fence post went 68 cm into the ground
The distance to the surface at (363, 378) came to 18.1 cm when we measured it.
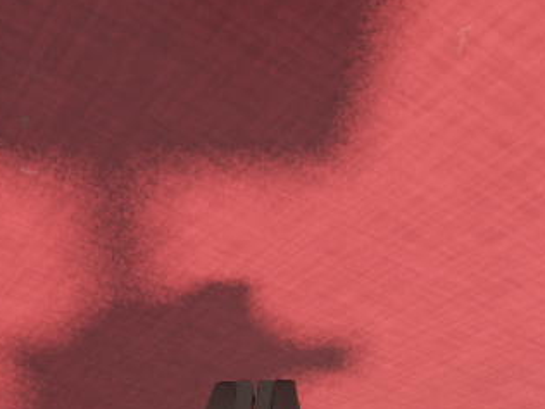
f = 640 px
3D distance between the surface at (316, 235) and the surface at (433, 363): 6.5 cm.
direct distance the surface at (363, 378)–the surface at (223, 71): 11.3 cm.
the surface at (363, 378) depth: 18.1 cm.
